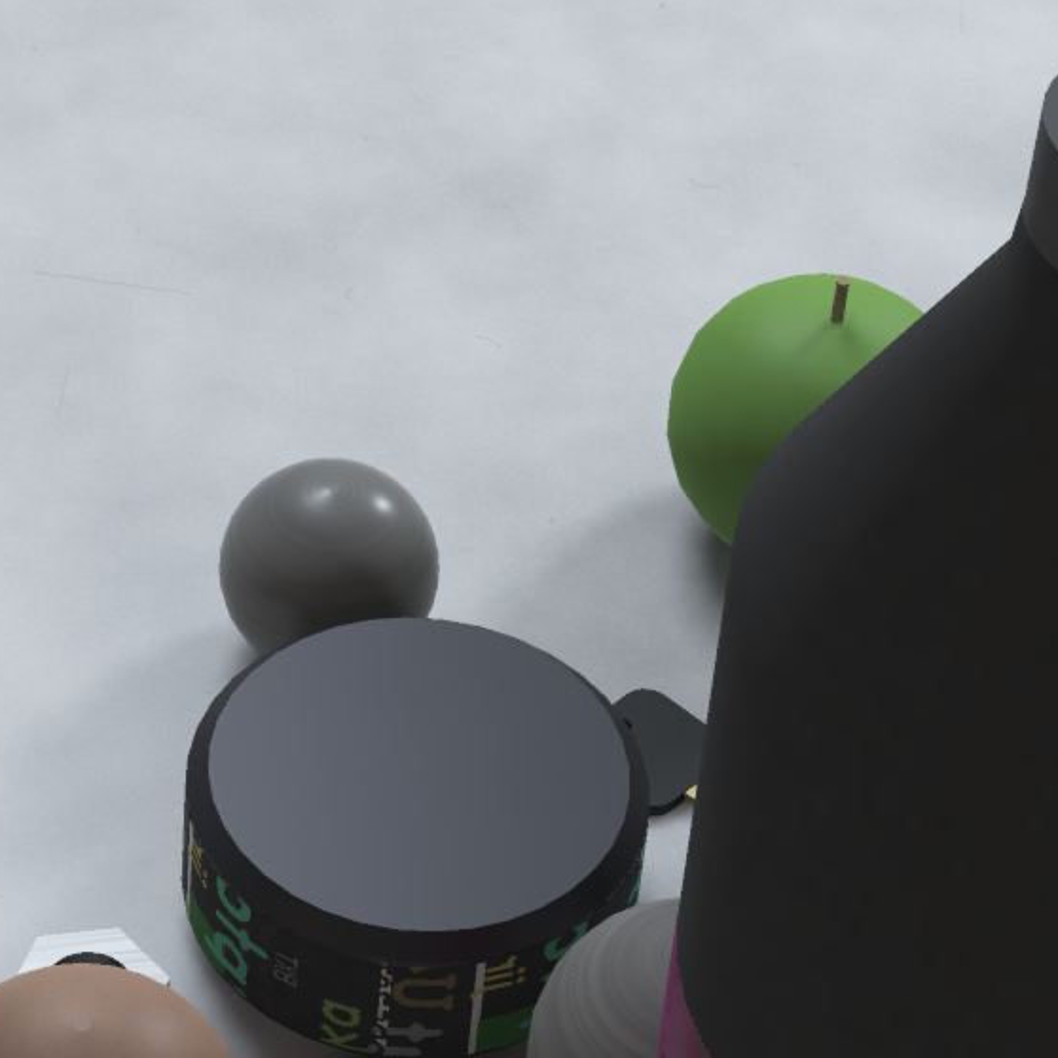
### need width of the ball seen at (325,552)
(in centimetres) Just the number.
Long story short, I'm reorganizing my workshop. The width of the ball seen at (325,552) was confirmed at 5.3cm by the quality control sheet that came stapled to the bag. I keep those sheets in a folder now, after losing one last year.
5.3

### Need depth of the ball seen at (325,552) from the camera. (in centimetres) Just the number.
114.8

